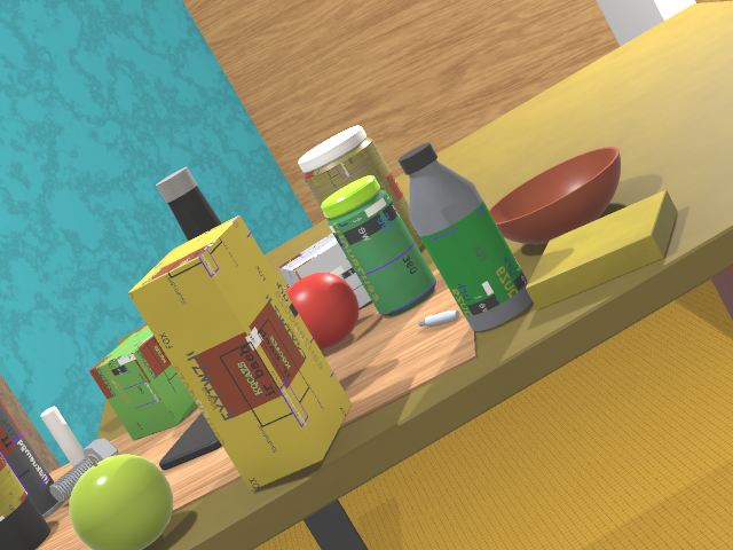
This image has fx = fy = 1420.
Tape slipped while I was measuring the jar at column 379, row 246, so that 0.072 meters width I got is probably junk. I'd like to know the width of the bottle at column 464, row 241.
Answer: Approx. 0.058 meters
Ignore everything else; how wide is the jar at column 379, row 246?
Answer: Approx. 0.062 meters
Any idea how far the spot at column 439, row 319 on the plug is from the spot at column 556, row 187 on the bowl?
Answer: Approx. 0.218 meters
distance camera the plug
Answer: Approx. 1.241 meters
